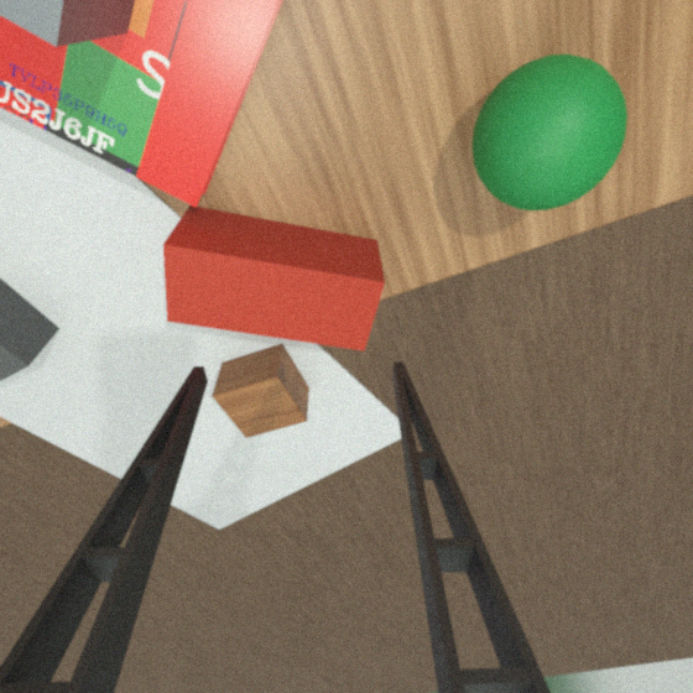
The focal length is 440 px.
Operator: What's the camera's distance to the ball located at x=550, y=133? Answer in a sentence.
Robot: The camera is 6.1 inches from the ball located at x=550, y=133.
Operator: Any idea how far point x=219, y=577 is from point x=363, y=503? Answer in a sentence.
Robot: I get 38.8 inches.
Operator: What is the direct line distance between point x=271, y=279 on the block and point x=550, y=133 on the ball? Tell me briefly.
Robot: 4.8 inches or so.
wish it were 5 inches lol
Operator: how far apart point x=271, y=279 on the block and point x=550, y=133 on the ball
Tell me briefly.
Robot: ~4.8 inches
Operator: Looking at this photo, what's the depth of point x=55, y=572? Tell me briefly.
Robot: About 86.8 inches from the camera.
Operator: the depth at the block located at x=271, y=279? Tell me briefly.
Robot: Approximately 7.7 inches.
